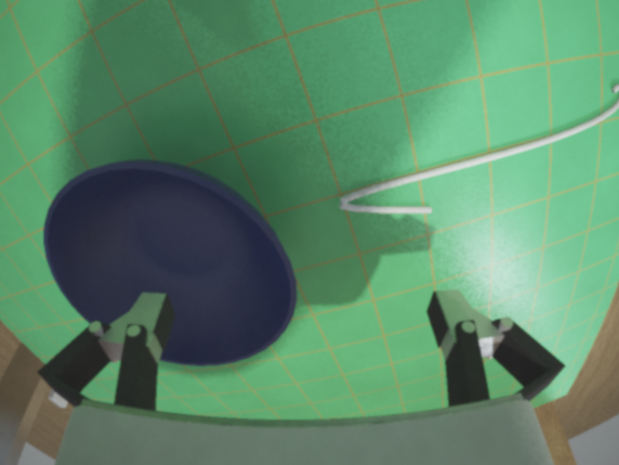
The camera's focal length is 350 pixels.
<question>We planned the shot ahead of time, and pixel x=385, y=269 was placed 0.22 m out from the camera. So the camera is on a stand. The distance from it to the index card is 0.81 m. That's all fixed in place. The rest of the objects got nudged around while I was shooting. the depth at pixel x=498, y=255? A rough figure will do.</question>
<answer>0.22 m</answer>
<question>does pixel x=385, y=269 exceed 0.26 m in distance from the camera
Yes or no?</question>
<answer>no</answer>
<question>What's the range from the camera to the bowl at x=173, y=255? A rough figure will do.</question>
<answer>0.21 m</answer>
